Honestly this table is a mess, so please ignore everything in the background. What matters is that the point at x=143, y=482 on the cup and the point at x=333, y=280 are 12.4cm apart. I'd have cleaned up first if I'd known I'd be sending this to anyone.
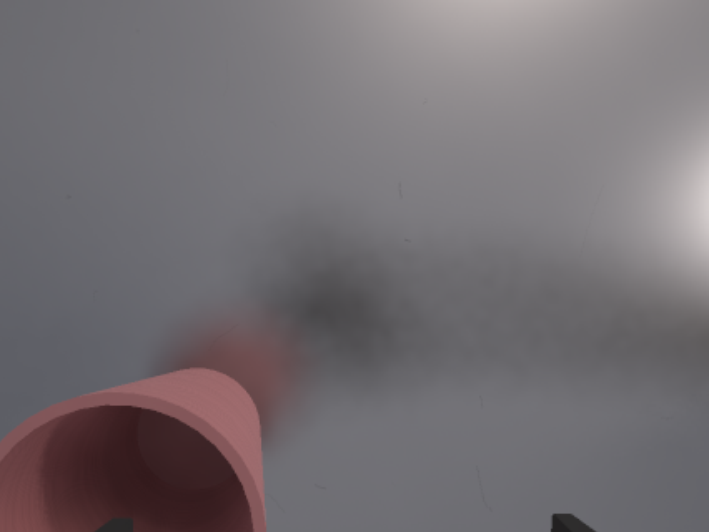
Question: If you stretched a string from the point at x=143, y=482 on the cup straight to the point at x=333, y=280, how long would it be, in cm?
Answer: 12.4cm

